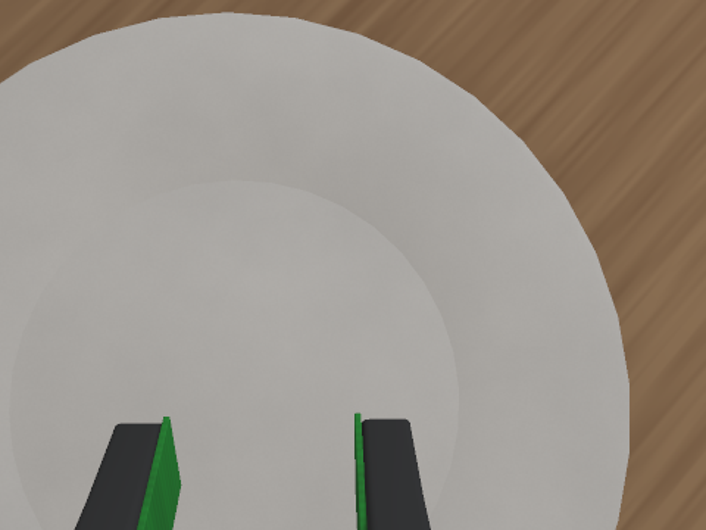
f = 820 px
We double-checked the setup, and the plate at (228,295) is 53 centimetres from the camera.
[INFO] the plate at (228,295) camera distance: 53 centimetres.
